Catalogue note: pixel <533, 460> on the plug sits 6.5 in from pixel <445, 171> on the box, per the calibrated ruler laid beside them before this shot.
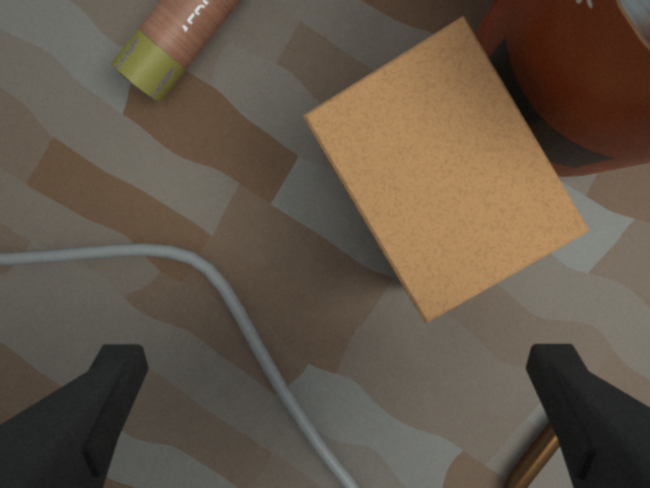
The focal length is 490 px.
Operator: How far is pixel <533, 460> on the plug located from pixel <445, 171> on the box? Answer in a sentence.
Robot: The stated value is 6.5 in.
